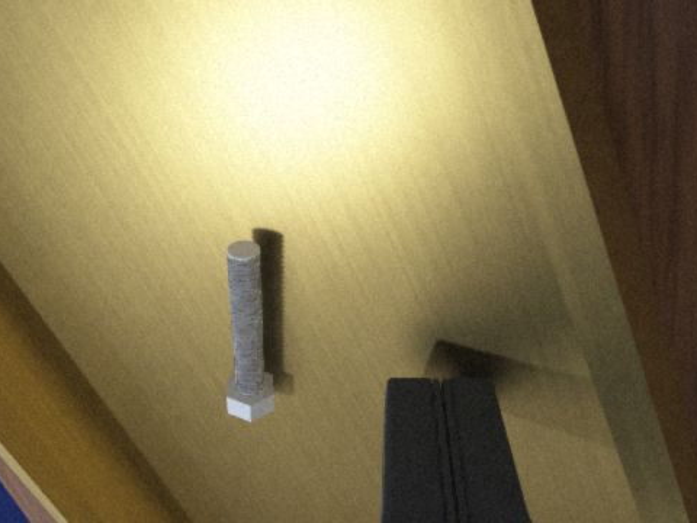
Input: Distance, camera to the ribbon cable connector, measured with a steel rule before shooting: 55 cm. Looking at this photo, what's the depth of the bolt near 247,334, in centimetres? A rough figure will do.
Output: 15
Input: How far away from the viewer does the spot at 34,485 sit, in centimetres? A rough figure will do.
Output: 20
